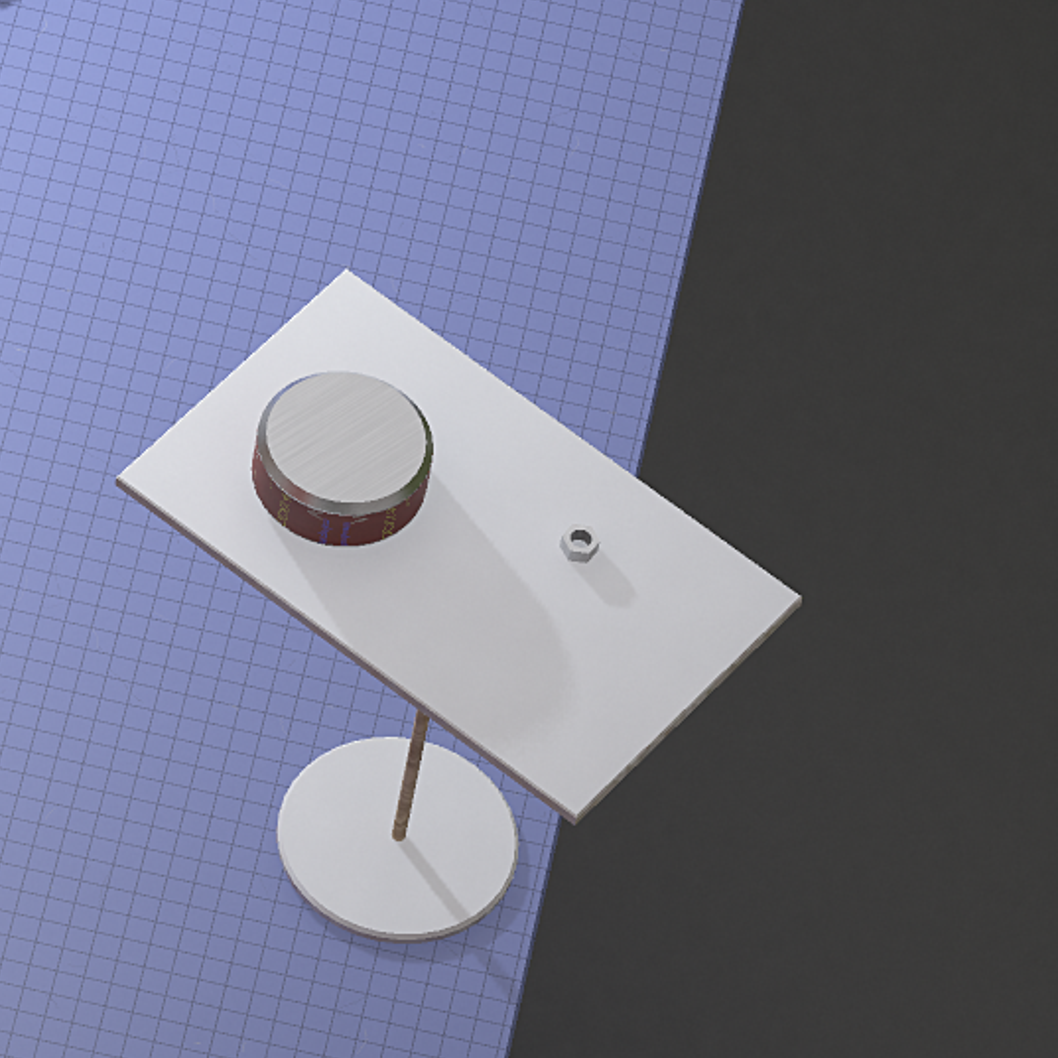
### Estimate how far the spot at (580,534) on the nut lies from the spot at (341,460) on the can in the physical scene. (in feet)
Around 0.4 feet.

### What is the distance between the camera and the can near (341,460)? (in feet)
Around 13.3 feet.

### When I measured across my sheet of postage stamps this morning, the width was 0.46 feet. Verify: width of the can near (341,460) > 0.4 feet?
No.

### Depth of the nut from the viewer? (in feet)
Around 13.4 feet.

